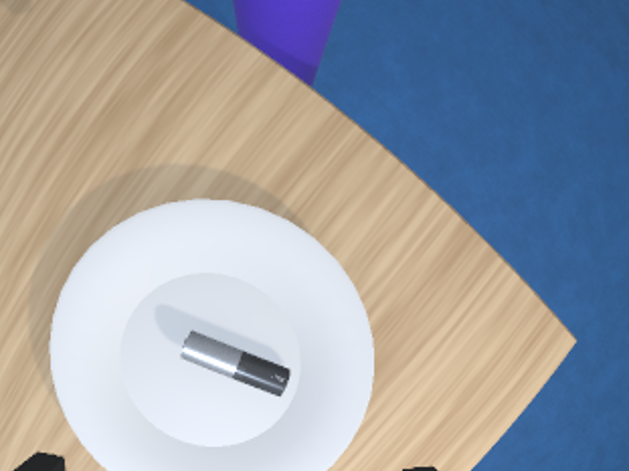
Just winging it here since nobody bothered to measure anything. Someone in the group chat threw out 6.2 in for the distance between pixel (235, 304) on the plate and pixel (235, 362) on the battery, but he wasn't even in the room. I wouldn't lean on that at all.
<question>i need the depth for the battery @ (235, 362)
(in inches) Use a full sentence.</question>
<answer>The z-distance from the camera to the battery @ (235, 362) is 10 in.</answer>
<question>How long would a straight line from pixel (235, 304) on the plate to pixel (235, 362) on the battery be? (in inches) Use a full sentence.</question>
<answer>In the real scene, pixel (235, 304) on the plate and pixel (235, 362) on the battery are separated by 1.4 in, point to point.</answer>
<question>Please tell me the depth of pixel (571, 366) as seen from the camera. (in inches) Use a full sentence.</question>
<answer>Seen from the camera, pixel (571, 366) lies at a depth of 40.9 in.</answer>
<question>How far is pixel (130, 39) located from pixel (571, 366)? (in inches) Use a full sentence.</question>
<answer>Taking depth into account, pixel (130, 39) and pixel (571, 366) are 47.2 in apart.</answer>
